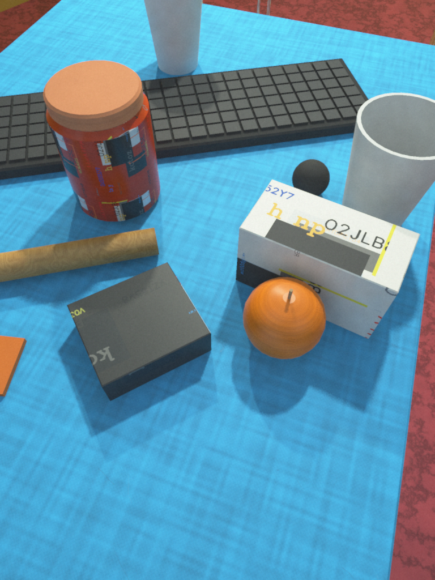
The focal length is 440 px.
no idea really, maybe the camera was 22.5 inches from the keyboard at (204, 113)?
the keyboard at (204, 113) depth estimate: 19.4 inches
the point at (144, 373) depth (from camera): 12.7 inches
